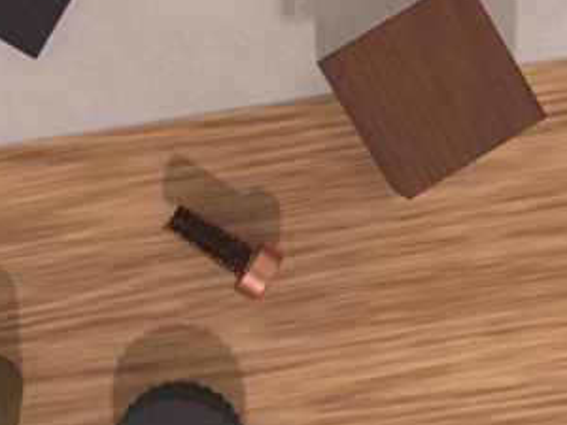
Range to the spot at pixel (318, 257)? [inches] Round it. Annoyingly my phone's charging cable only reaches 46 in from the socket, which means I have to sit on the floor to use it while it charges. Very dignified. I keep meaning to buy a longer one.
about 9 in

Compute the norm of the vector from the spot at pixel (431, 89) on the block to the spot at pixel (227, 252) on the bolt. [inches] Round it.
about 3 in

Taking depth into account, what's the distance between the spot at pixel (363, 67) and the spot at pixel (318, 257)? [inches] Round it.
about 2 in

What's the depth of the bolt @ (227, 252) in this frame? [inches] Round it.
about 9 in

